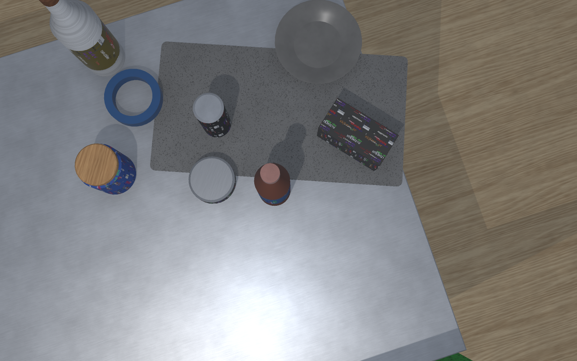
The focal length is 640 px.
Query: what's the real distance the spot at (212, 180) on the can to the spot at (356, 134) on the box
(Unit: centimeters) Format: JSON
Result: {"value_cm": 27.4}
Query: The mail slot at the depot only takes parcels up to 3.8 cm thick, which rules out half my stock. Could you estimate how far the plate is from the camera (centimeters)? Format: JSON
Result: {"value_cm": 122.9}
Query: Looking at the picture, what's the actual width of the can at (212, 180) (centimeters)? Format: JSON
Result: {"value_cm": 8.4}
